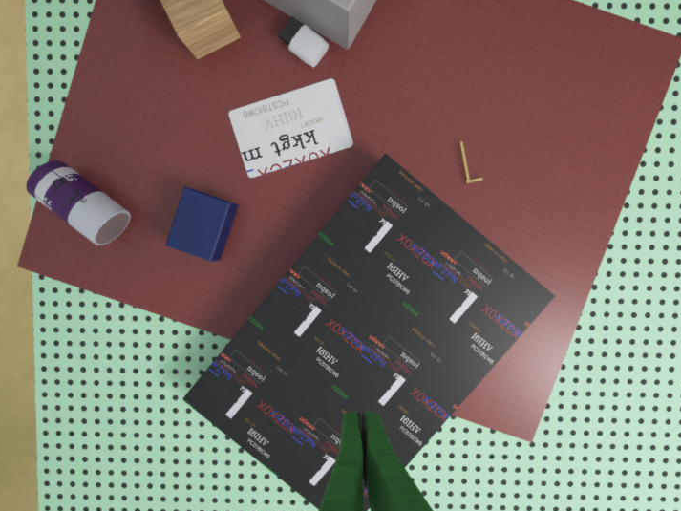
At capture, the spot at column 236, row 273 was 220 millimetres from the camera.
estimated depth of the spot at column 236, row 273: 220 millimetres
